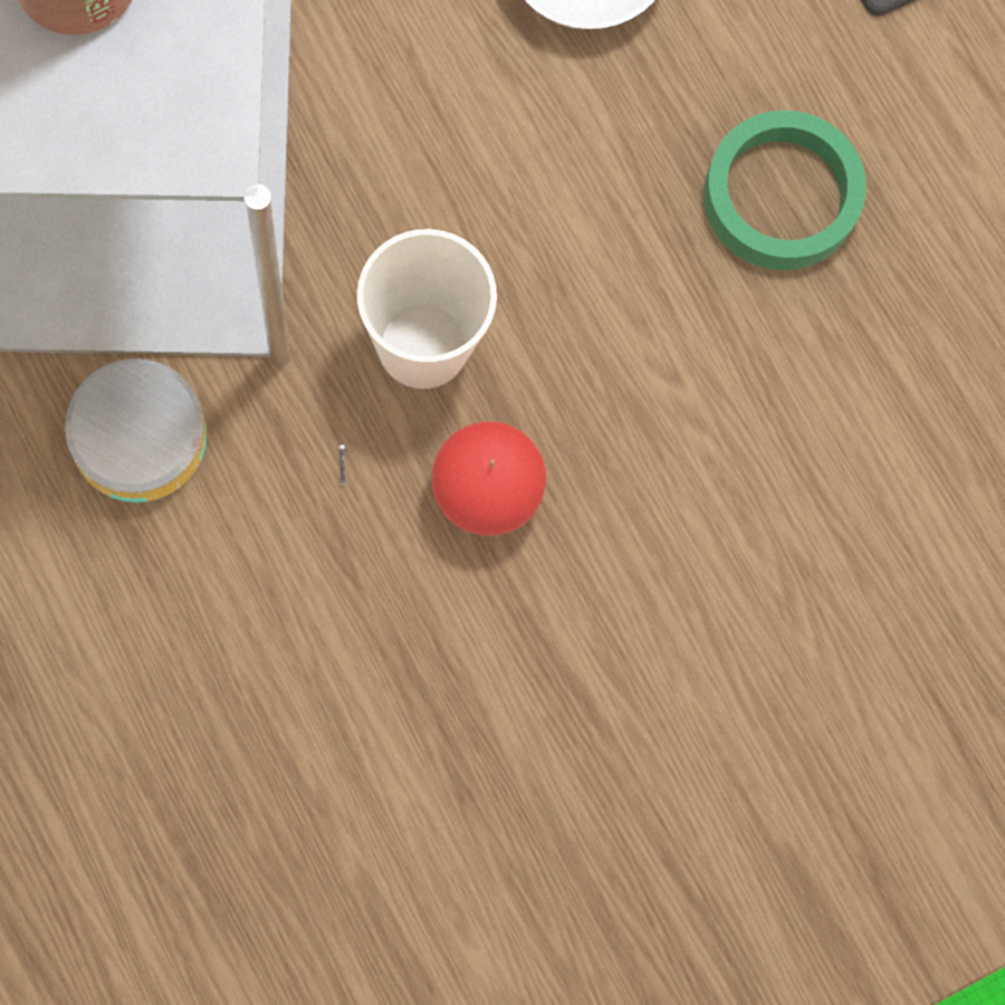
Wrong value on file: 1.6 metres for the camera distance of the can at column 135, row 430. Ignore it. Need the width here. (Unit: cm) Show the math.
Depth ≈ 136.1 cm
Edges: (68, 447), (203, 413)
Span in pixels = √((203 - 68)² + (447 - 413)²) = 139 px
Focal length ≈ 2220 px
Actual span = depth × span in pixels / focal length = 136.1 × 139 / 2220 = 8.5 cm
